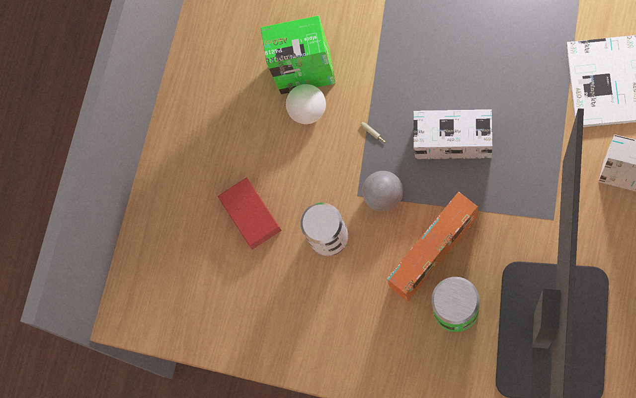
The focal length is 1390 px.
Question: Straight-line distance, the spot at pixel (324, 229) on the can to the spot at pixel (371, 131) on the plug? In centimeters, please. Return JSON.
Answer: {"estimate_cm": 23}

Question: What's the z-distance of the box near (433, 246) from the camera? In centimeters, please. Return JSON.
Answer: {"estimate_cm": 219}

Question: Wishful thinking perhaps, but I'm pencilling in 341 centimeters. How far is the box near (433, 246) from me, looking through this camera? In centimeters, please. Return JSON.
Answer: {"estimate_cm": 219}

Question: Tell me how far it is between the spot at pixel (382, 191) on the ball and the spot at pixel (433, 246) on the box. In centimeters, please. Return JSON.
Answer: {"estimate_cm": 13}

